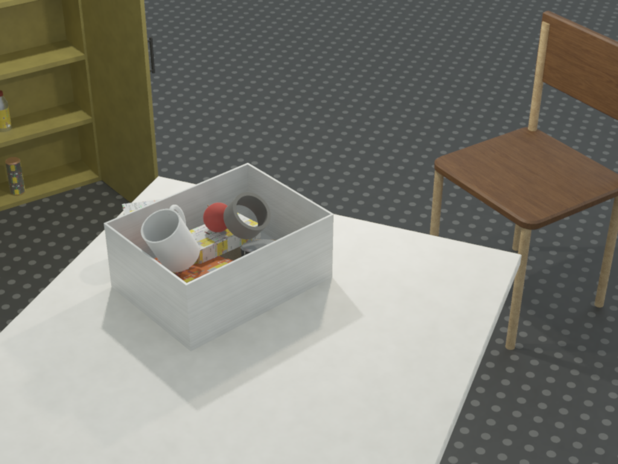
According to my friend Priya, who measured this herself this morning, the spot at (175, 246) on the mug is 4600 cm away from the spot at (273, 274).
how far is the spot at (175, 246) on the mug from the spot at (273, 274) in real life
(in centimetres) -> Roughly 22 cm. The 4600 cm figure must have the wrong number or unit.
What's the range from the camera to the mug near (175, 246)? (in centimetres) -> Approx. 226 cm
